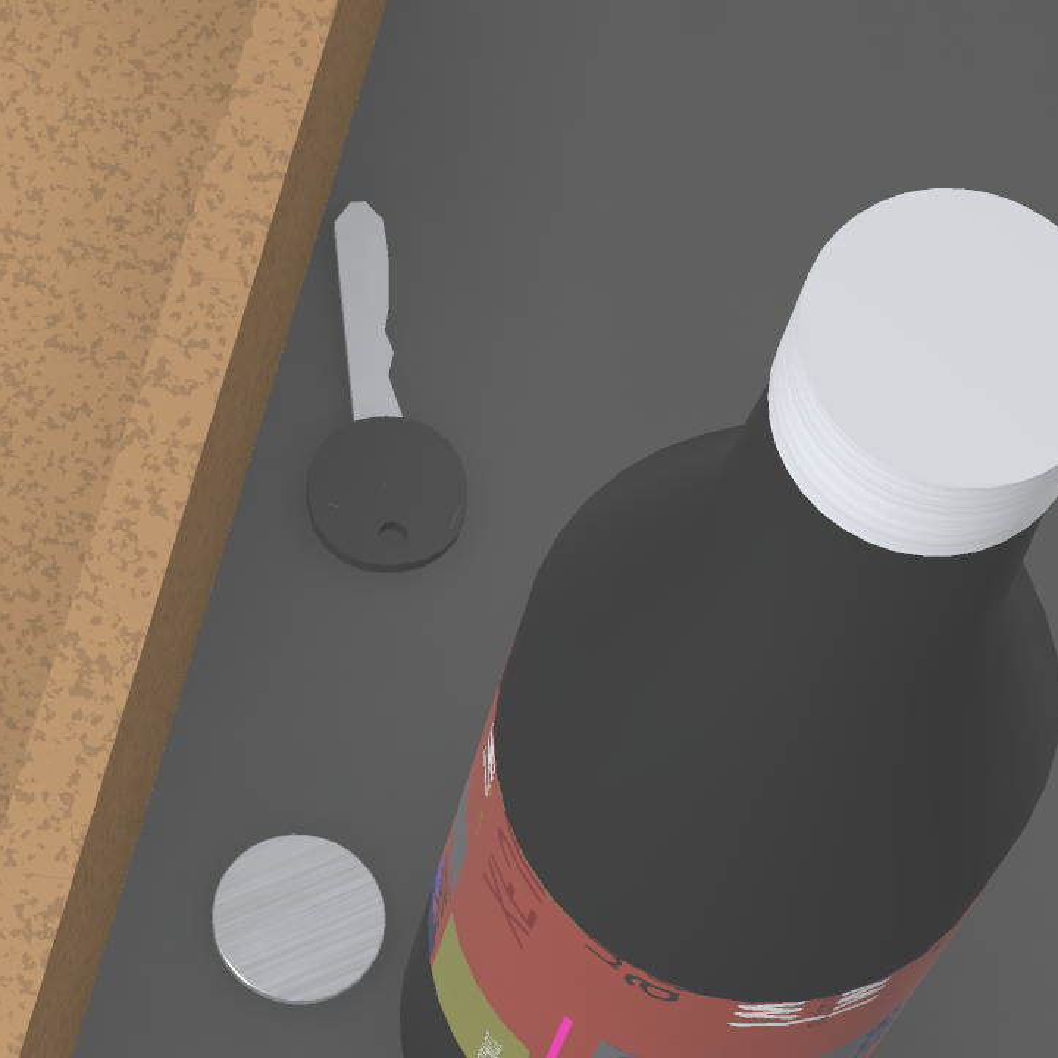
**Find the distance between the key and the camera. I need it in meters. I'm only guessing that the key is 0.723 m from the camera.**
0.684 m

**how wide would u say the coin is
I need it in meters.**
0.023 m

